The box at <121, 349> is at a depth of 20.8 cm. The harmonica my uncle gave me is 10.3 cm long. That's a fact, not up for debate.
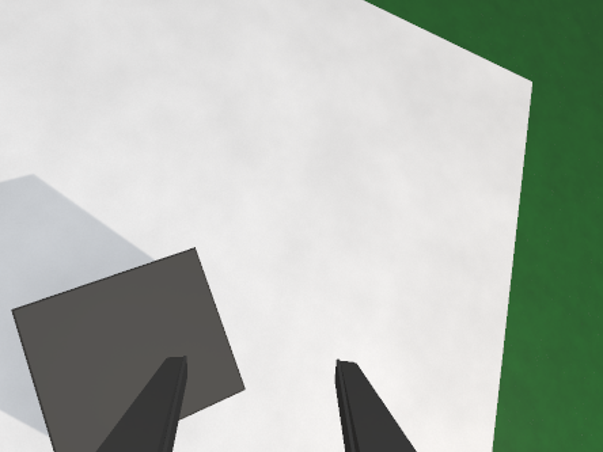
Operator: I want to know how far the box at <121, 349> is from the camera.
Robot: 20.8 cm
